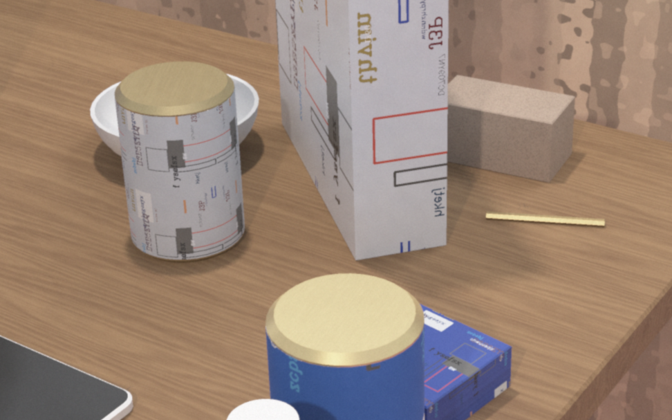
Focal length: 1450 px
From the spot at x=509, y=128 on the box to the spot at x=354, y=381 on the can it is 15.3 inches.
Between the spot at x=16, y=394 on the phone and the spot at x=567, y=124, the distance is 16.9 inches.
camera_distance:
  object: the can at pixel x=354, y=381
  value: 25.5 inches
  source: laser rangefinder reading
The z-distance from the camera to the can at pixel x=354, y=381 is 25.5 inches.
